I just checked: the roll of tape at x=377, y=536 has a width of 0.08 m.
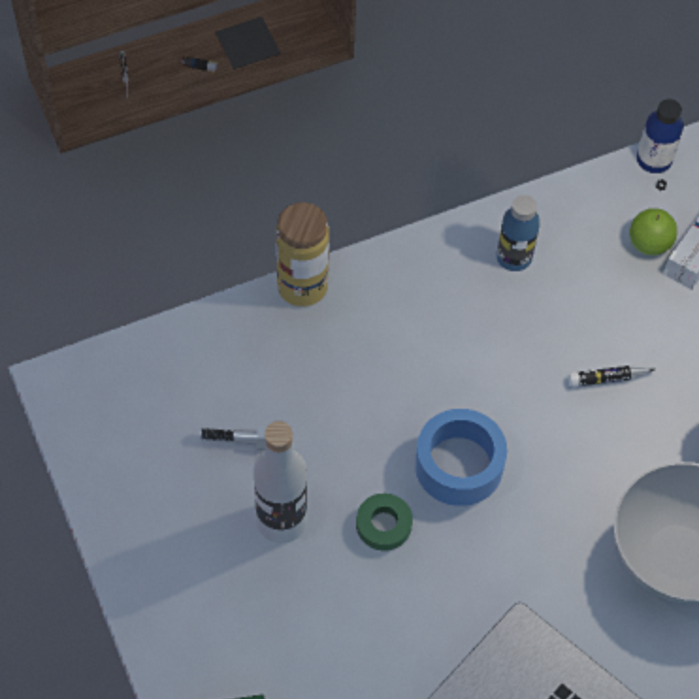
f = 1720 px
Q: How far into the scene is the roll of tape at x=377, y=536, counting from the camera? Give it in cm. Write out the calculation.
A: Actual size = 8.0 cm (from the question)
Endpoints: (357, 521), (411, 521)
Size in the image = 411 − 357 = 54 px
Distance from the camera = focal length × actual size ÷ size in the image = 1720 × 8.0 ÷ 54 = 254.8 cm
